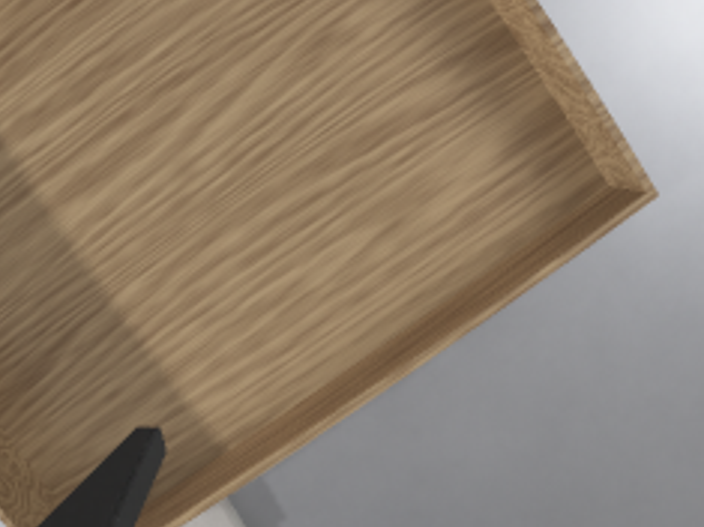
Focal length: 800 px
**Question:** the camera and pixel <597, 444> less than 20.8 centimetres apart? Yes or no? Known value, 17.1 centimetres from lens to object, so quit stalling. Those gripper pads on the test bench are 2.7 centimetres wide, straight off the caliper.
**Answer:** Yes

